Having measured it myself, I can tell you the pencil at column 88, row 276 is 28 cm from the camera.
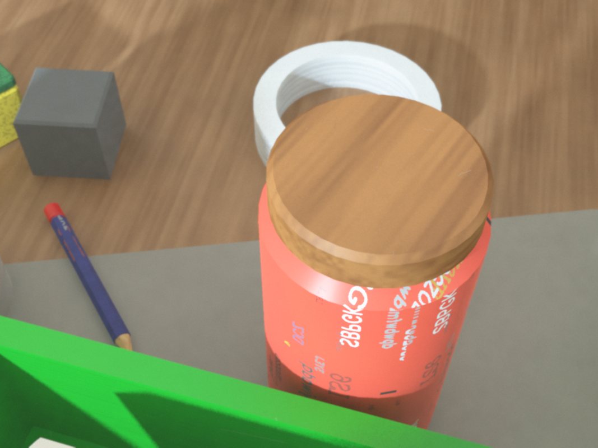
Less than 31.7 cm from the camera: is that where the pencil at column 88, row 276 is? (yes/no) Yes.
